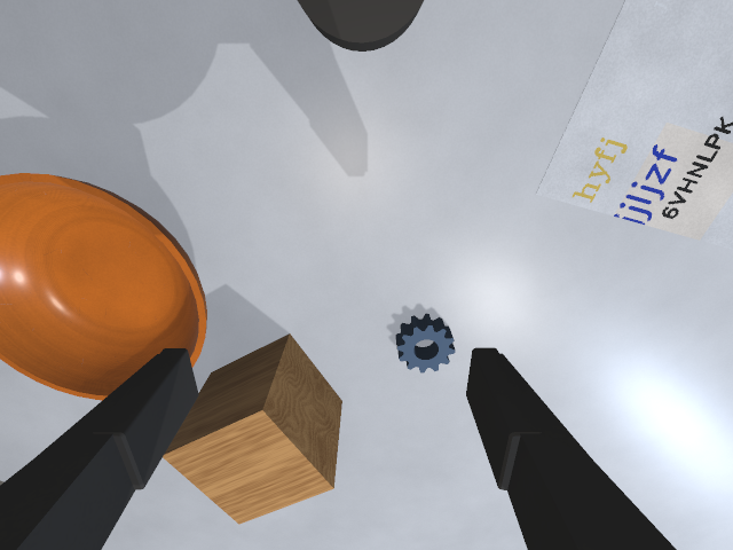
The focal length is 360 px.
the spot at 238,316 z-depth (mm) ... 185
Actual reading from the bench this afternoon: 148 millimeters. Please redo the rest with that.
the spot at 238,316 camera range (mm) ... 148
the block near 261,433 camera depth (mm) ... 117
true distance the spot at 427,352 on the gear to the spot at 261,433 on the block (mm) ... 70
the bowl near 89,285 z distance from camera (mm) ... 139
